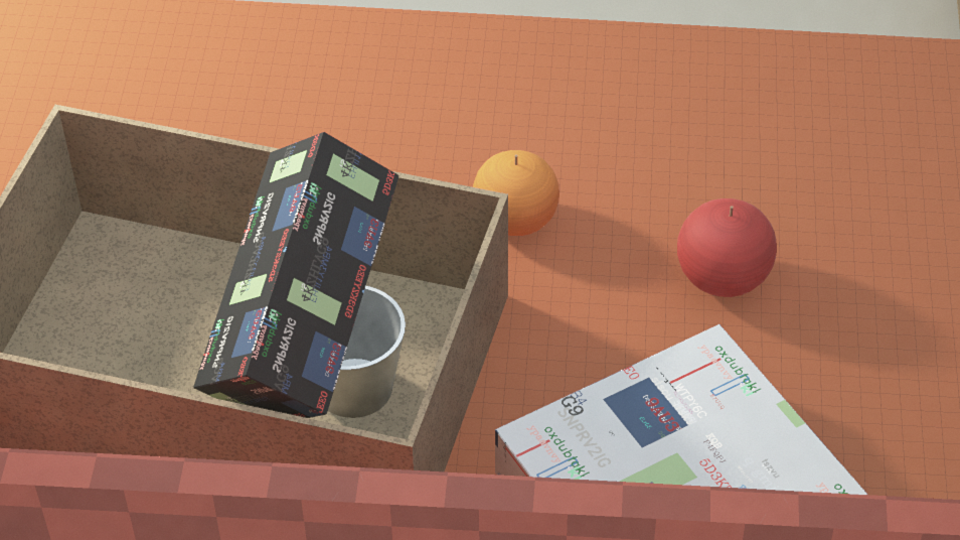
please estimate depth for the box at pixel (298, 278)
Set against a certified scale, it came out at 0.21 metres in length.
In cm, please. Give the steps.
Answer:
True span ≈ 21.0 cm, as given
Opposite edges: (258, 407), (339, 141)
Span in pixels = sqrt((339 - 258)^2 + (407 - 141)^2) = 278 px
Focal length ≈ 2070 px
Distance from the camera = focal length * true span / span in pixels = 2070 * 21.0 / 278 = 156.4 cm
